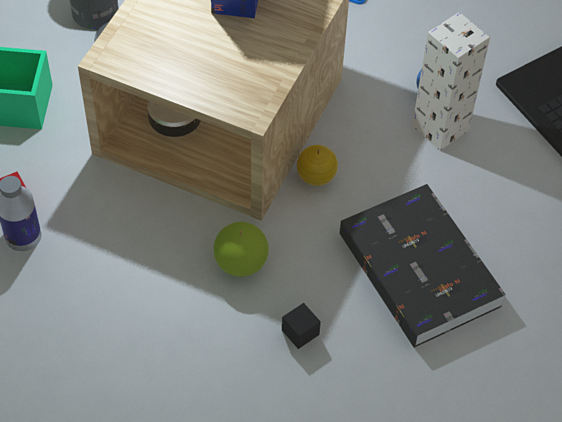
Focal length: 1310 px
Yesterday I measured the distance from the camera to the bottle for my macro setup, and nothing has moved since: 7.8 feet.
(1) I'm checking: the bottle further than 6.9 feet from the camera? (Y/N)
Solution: Y
